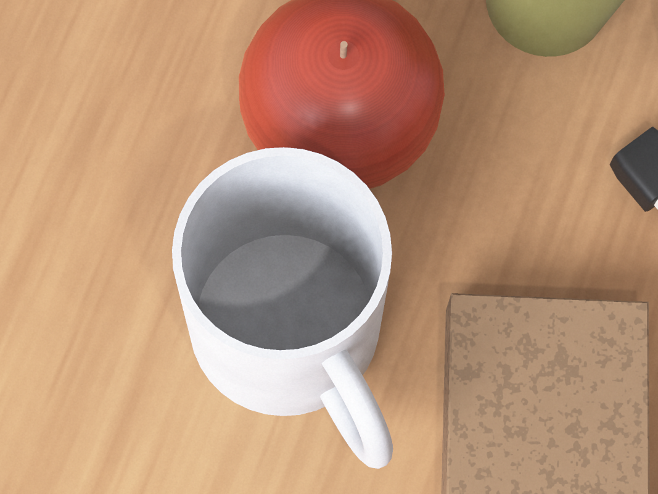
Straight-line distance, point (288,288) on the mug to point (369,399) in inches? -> 4.1
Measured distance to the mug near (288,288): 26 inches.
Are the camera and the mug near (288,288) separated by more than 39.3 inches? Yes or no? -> no
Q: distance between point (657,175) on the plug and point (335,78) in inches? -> 5
